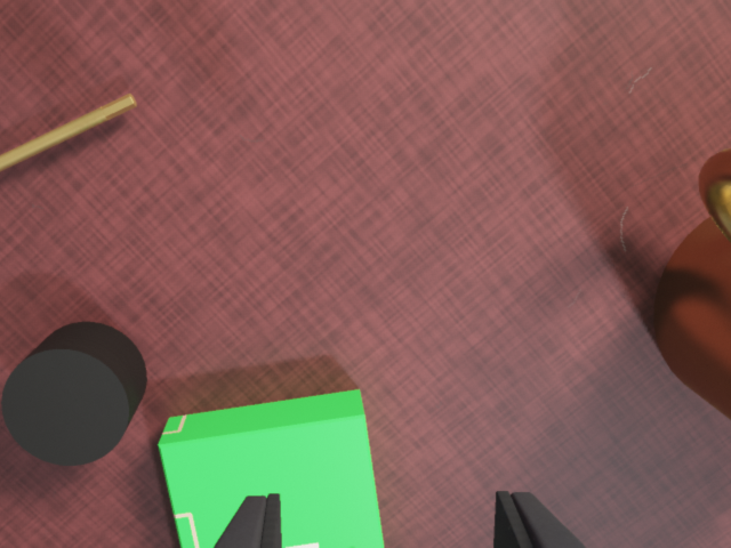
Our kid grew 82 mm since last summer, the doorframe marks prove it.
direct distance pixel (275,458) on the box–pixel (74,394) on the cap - 68 mm.
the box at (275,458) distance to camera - 242 mm.
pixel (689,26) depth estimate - 241 mm.
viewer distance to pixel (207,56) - 231 mm.
